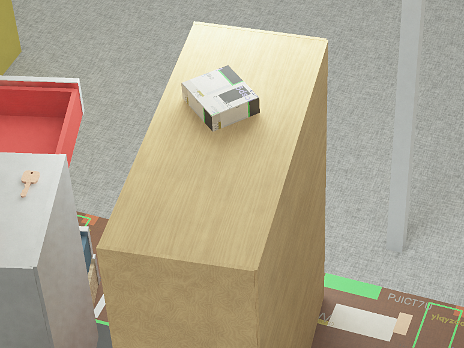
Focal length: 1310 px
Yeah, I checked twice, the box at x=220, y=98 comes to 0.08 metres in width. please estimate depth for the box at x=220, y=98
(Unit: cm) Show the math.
Physical size = 8.0 cm (as stated)
Endpoints: (193, 109), (248, 86)
Size in the image = sqrt((248 - 193)^2 + (109 - 86)^2) = 60 px
Depth = focal length * physical size / size in the image = 1310 * 8.0 / 60 = 174.7 cm
